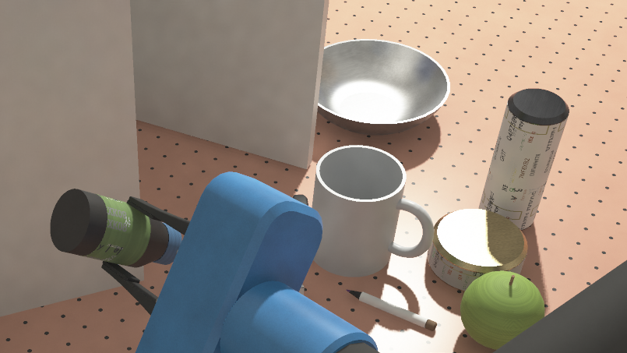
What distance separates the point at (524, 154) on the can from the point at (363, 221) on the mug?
About 16.1 cm, straight-line.
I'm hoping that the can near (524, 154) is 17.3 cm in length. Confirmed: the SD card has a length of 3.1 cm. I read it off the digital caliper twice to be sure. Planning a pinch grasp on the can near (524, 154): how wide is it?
Around 5.3 cm, I'd say.
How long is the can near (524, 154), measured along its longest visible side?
I make the can near (524, 154) about 12.1 cm.
